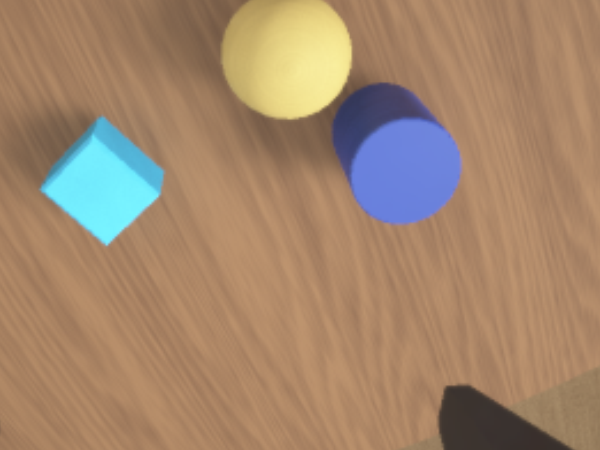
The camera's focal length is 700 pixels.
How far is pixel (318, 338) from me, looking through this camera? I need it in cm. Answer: approx. 28.4 centimeters
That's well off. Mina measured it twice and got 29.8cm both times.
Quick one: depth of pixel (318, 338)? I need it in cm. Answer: 29.8 centimeters
